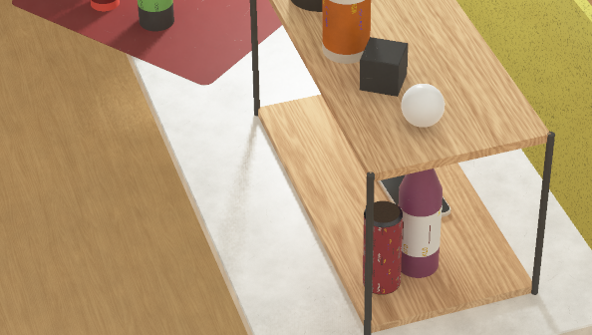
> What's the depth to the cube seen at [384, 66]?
2.21 m
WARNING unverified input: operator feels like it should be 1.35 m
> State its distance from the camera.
2.21 m
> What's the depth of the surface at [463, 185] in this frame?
2.51 m
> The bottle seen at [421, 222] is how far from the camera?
2.3 m
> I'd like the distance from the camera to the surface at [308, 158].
2.57 m
